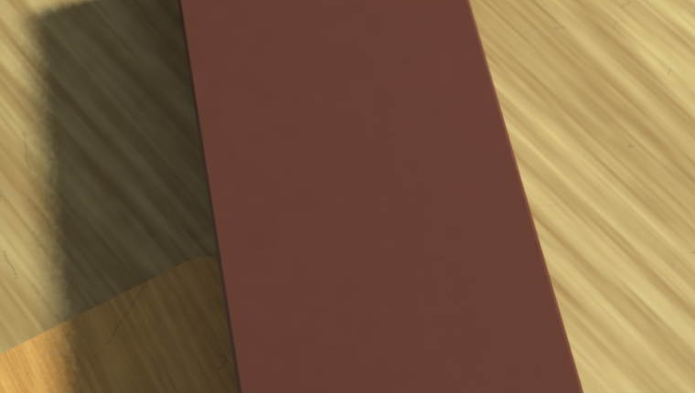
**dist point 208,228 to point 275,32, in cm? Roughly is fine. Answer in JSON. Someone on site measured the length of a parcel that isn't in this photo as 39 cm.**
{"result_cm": 5}

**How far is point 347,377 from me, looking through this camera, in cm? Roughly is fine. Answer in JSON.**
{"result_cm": 29}

